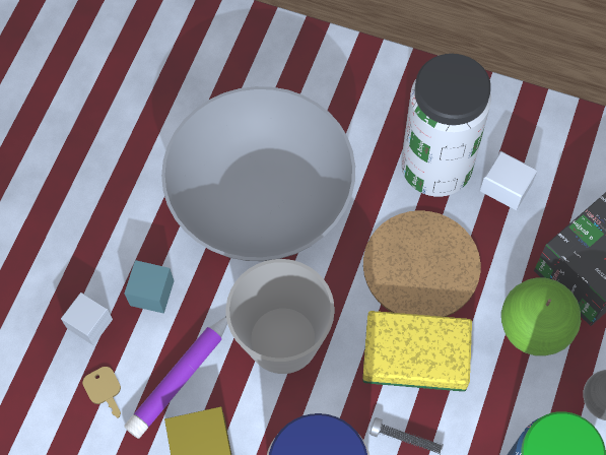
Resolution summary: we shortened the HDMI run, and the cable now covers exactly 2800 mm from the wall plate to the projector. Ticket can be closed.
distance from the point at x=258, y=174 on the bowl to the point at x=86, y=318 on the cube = 208 mm.
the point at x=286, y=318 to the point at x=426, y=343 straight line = 126 mm.
